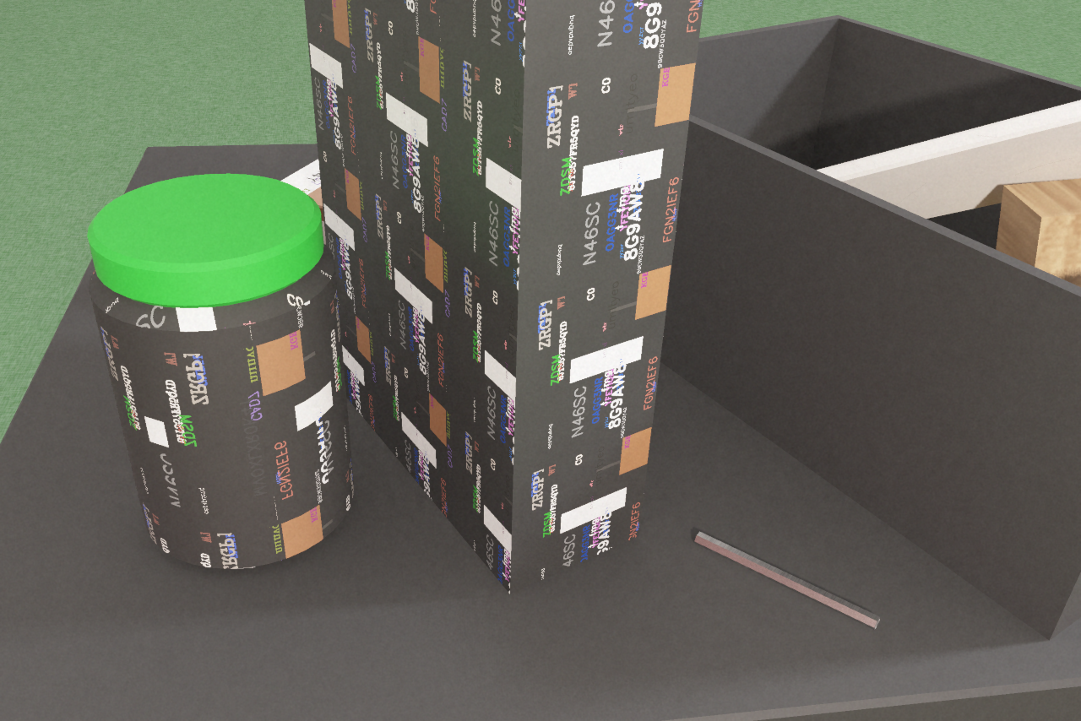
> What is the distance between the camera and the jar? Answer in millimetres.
I'd say 303 millimeters.
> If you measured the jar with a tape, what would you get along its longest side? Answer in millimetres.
Around 136 millimeters long.
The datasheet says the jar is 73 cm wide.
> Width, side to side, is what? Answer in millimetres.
Roughly 73 millimeters. The 73 cm figure must have the wrong number or unit.
